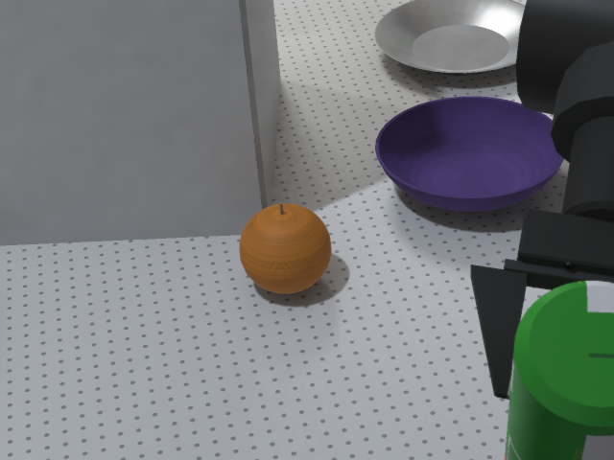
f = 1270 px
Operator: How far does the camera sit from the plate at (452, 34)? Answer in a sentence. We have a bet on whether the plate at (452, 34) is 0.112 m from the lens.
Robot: In camera coordinates, the plate at (452, 34) has a depth of 1.341 m.
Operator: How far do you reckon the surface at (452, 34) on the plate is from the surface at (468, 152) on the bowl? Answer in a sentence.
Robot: The segment joining the surface at (452, 34) on the plate and the surface at (468, 152) on the bowl has a length of 0.233 m.
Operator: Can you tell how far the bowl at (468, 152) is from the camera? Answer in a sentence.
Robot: The distance between the lens and the bowl at (468, 152) is 1.153 m.
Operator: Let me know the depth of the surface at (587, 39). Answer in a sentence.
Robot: The z-distance from the camera to the surface at (587, 39) is 0.677 m.
